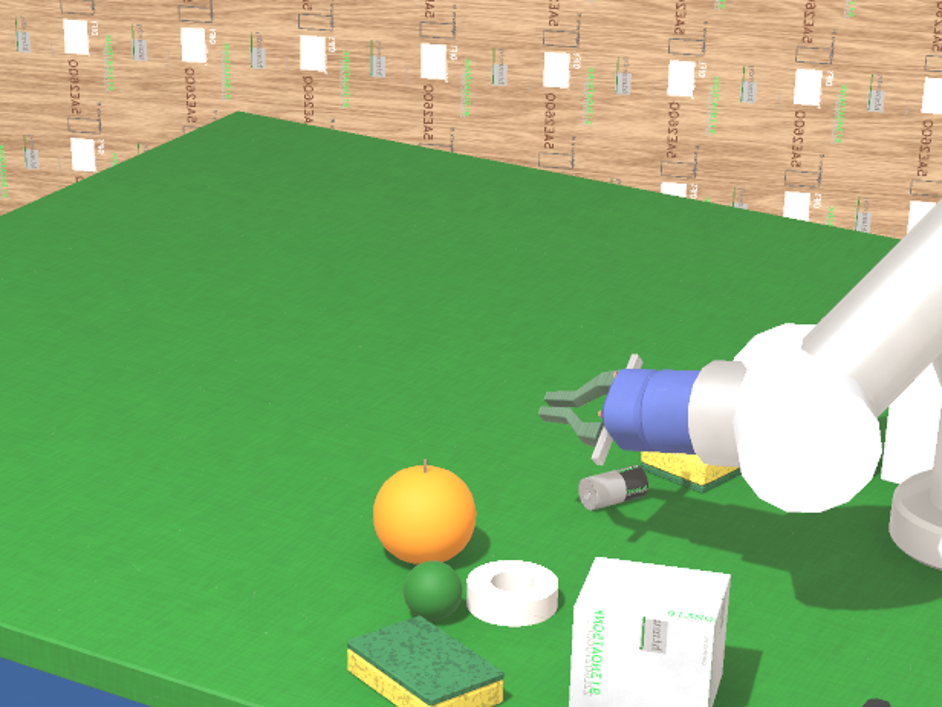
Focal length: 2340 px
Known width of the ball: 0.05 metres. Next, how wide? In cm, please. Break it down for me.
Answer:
True size ≈ 5.0 cm (given)
So the width is 5.0 cm.
